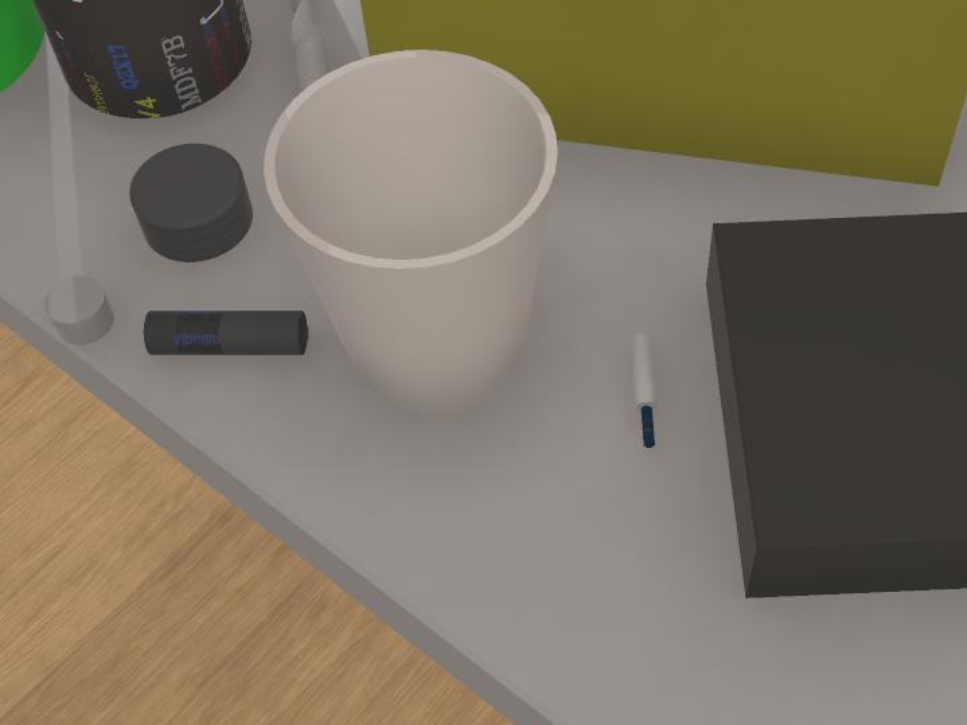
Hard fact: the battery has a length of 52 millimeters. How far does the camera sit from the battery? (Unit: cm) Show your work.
Physical size ≈ 5.2 cm, as given
Edges: (144, 332), (308, 332)
Apparent size = 308 − 144 = 164 px
Focal length ≈ 1460 px
Distance = focal length × physical size / apparent size = 1460 × 5.2 / 164 = 46.3 cm
